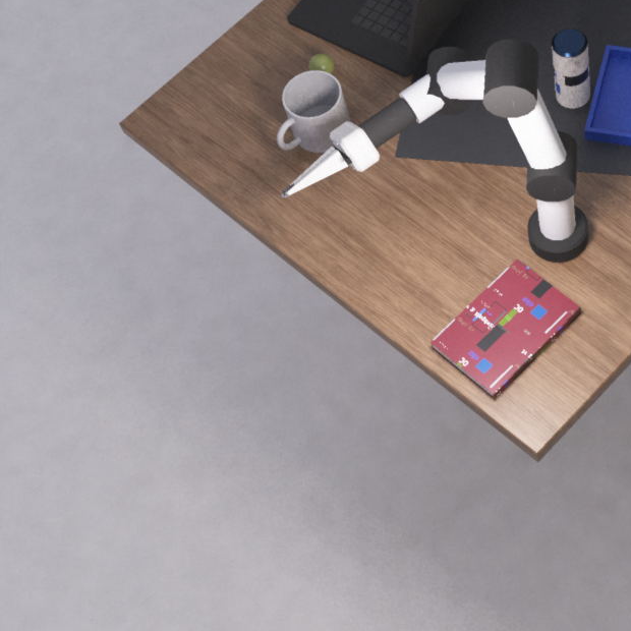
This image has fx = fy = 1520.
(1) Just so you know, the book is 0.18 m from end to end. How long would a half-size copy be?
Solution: 0.09 m
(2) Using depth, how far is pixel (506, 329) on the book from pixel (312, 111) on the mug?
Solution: 0.5 m
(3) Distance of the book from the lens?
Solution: 2.12 m
